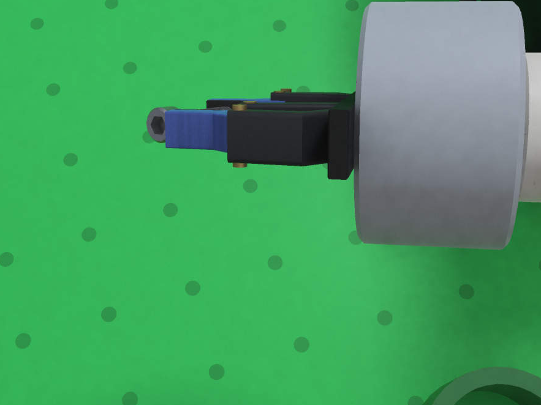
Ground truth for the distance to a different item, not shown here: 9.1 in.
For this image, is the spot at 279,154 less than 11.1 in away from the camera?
Yes
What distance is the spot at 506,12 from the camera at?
Around 9.6 in
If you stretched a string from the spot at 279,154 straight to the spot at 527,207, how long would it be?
Around 14 in
